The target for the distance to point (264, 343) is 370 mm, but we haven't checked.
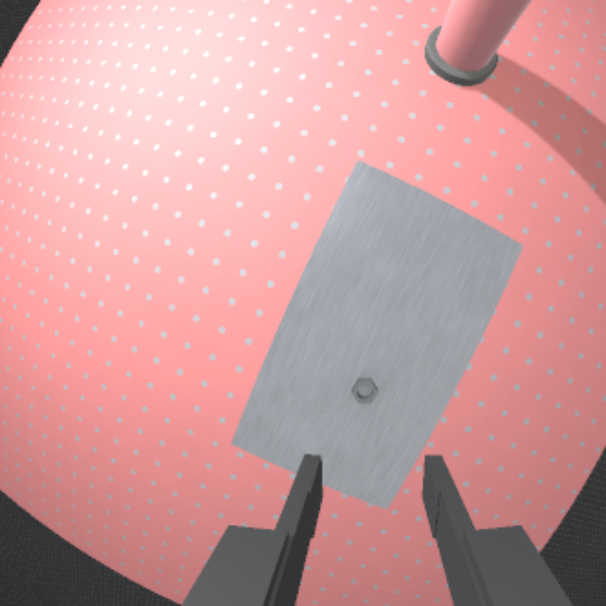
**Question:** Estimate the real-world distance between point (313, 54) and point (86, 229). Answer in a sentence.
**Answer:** In the real scene, point (313, 54) and point (86, 229) are separated by 364 mm, point to point.

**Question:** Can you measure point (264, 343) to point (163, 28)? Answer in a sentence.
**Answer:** A string stretched from point (264, 343) to point (163, 28) would measure 472 mm.

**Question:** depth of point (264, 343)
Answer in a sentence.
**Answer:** The range from the camera to point (264, 343) is 427 mm.

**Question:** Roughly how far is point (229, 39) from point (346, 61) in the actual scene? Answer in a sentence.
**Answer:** A string stretched from point (229, 39) to point (346, 61) would measure 161 mm.

